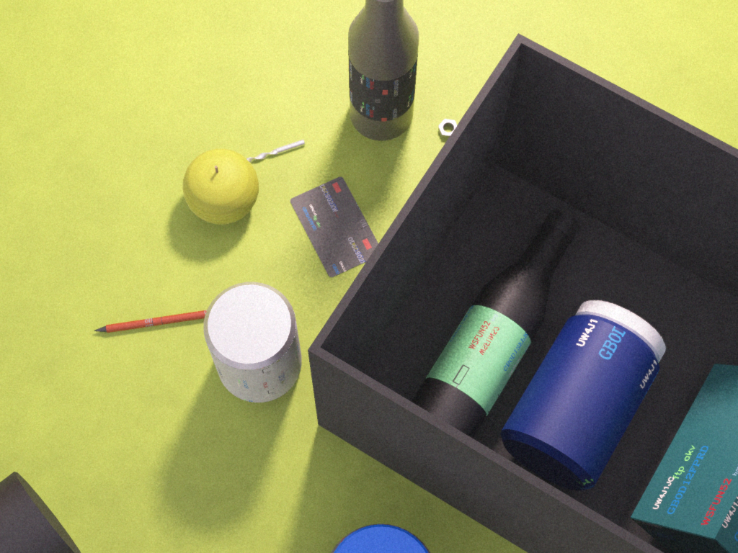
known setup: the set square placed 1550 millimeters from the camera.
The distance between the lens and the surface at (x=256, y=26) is 1251 millimeters.
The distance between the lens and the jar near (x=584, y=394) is 1033 millimeters.
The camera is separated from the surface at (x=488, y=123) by 1054 millimeters.
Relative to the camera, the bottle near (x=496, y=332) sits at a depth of 1079 millimeters.
